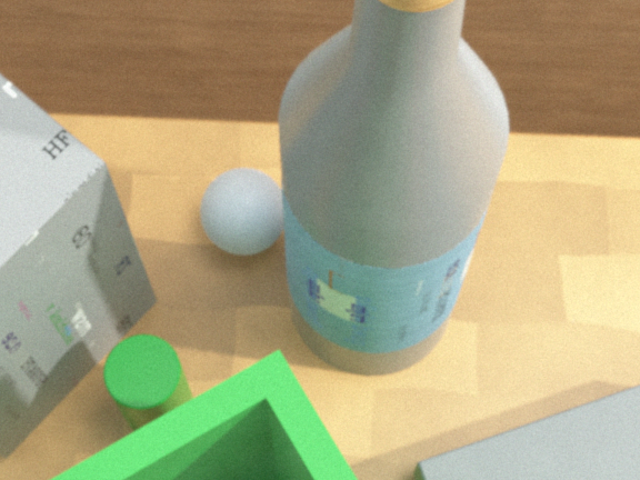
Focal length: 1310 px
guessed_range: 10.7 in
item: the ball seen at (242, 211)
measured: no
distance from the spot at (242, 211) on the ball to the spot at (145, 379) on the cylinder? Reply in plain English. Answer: Roughly 3.7 in.
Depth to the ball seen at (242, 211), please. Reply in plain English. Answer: It's 22.8 in away.
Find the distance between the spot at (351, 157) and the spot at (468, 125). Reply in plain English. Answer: roughly 1.4 in
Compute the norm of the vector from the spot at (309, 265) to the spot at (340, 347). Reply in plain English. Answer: Estimated: 3.2 in.
